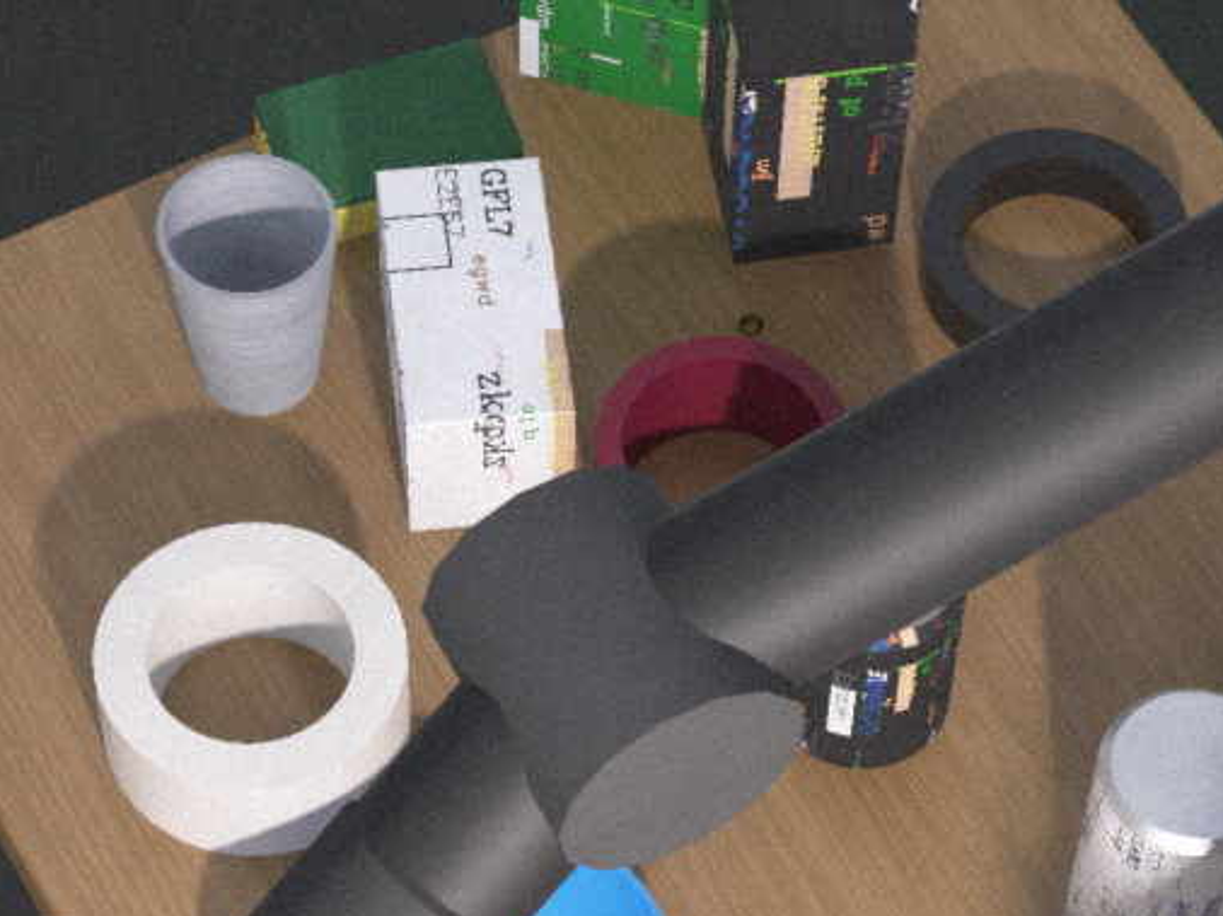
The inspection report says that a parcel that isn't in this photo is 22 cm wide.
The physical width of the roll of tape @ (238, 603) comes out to 11 cm.
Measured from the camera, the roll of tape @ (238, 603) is 168 cm away.
